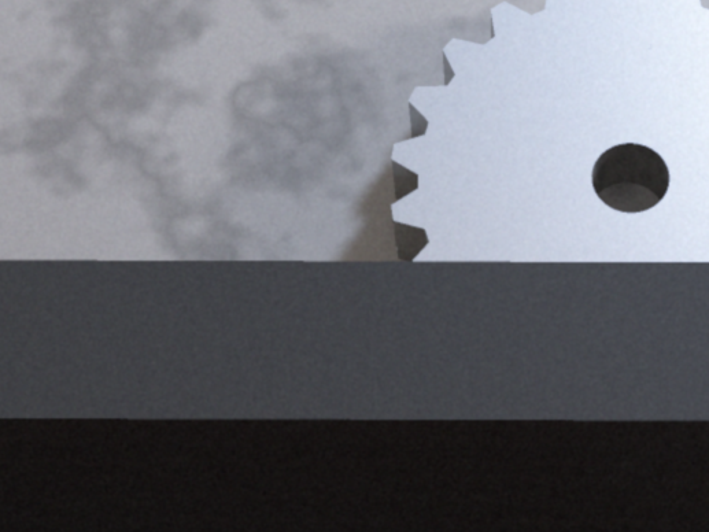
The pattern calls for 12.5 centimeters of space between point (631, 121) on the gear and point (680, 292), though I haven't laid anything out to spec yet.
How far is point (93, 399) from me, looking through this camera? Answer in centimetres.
12.4
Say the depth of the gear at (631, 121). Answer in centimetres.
25.2
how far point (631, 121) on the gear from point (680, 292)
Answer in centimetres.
13
